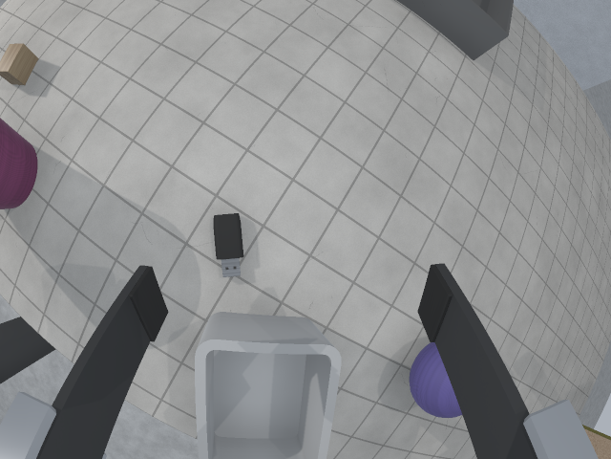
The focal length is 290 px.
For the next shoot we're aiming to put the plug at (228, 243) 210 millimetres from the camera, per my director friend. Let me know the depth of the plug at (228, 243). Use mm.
It's roughly 187 millimetres from the lens.

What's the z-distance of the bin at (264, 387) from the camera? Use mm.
194 millimetres from the camera.

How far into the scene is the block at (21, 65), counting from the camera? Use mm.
141 millimetres from the camera.

